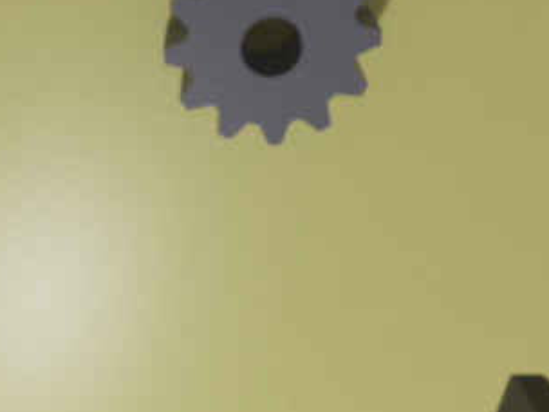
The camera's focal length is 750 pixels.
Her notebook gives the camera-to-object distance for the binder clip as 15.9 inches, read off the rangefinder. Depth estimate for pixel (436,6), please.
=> 7.6 inches
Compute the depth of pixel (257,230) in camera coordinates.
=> 8.8 inches
